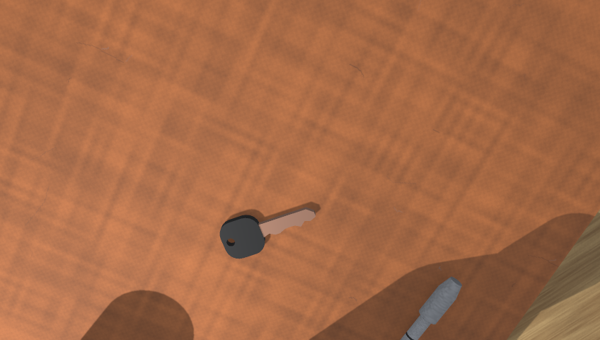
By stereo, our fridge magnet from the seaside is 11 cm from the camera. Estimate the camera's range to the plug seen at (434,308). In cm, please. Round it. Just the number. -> 28
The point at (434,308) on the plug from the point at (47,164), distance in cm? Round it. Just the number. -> 19
